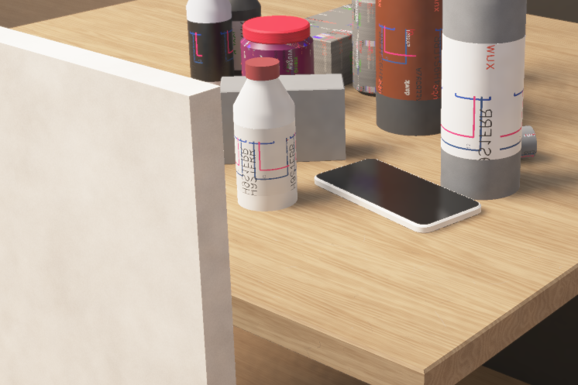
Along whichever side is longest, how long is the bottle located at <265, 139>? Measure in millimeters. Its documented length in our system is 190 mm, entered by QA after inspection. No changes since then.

190 mm.

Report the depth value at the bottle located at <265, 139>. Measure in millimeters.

Roughly 1401 mm.

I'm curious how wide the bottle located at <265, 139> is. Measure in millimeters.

Roughly 73 mm.

